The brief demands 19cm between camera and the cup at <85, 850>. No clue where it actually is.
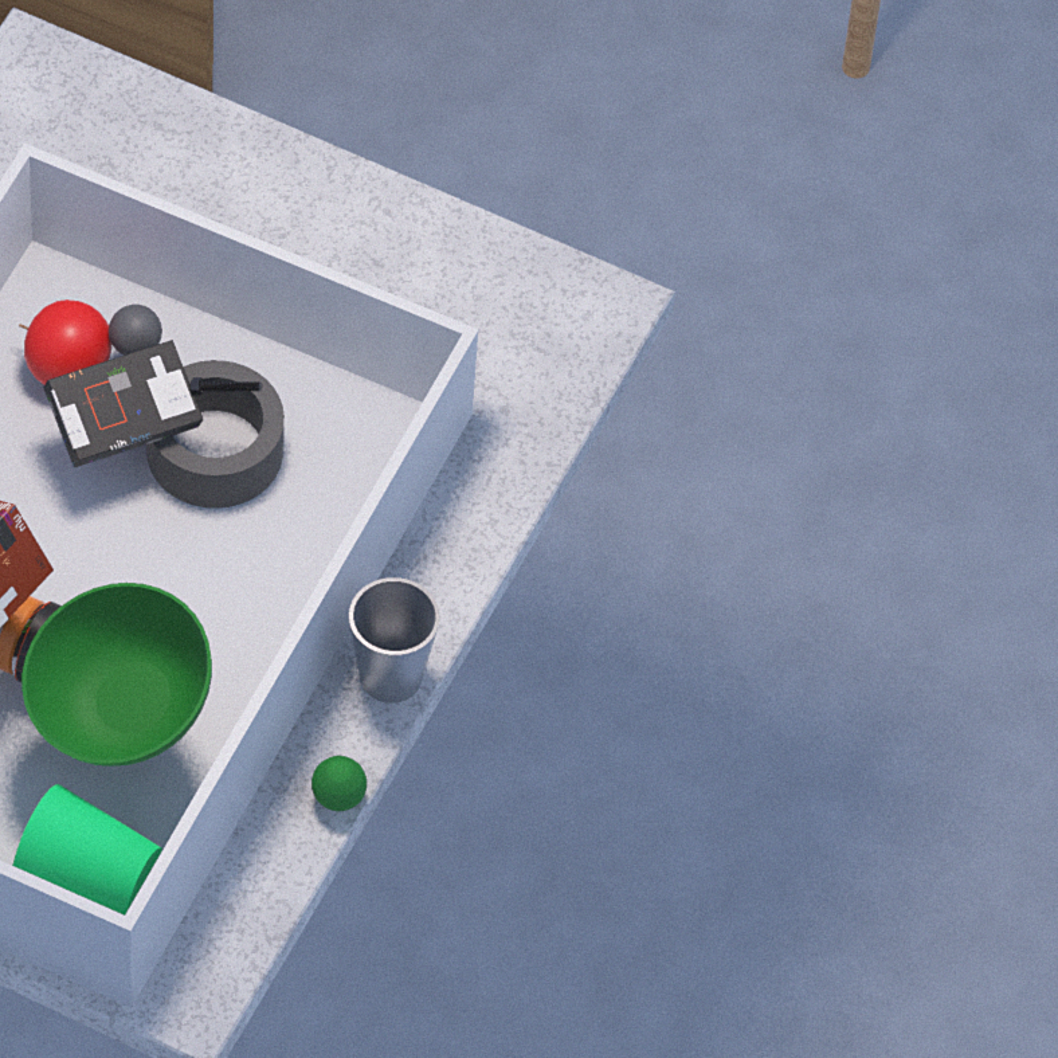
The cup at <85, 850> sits 471cm from the camera.
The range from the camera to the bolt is 492cm.
